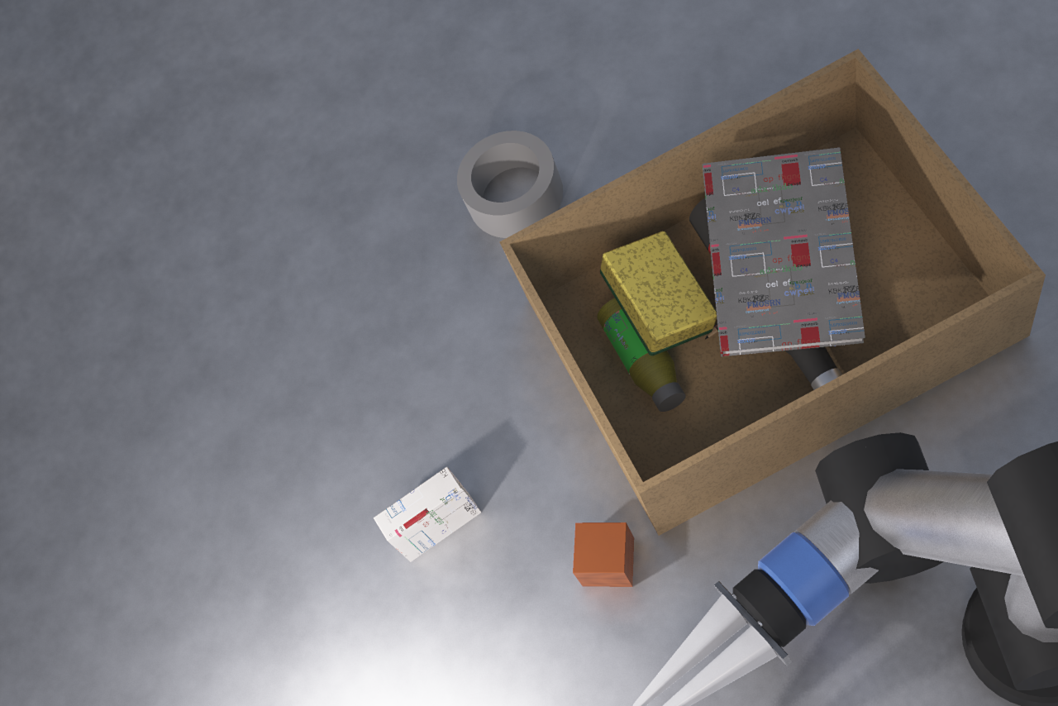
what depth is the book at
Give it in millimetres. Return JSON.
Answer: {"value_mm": 1187}
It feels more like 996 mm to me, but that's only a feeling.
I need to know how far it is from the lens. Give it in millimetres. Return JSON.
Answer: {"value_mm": 1187}
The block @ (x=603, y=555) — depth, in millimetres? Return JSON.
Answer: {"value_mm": 1159}
